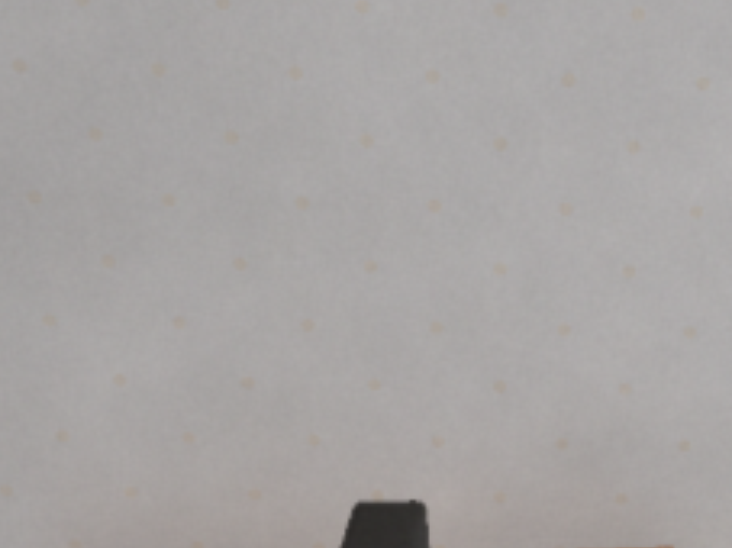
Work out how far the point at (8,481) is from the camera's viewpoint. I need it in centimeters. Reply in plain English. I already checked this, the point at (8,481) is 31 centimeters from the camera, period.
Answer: In camera coordinates, the point at (8,481) has a depth of 31 centimeters.
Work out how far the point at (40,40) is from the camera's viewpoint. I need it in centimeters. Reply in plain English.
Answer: The z-distance from the camera to the point at (40,40) is 27.9 centimeters.
